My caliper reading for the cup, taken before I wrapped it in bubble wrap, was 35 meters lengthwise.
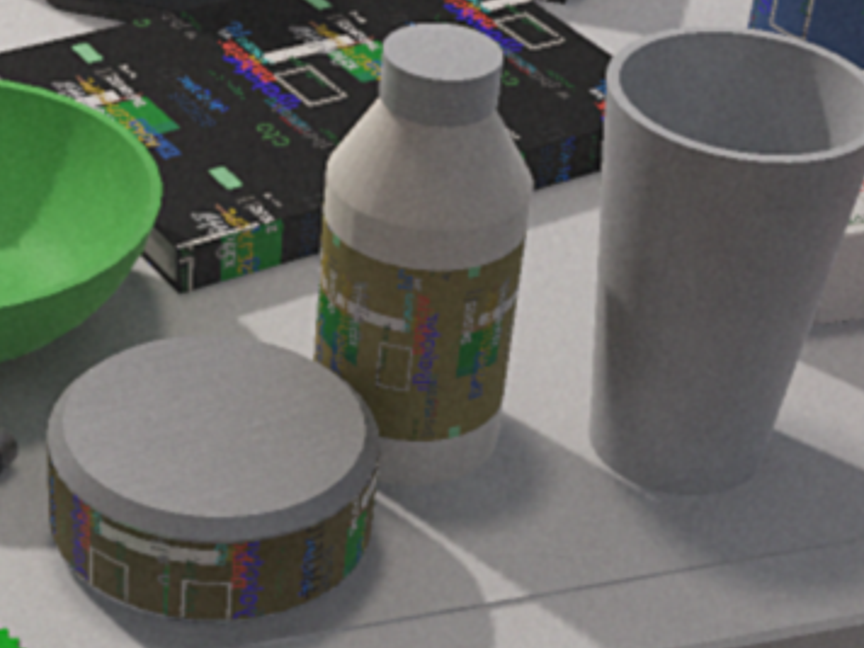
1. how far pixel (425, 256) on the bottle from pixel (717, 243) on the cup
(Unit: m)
0.073 meters
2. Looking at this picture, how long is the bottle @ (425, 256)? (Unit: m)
0.124 meters
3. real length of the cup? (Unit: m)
I think there's been a mix-up: it looks like 0.123 meters, not 35 meters.
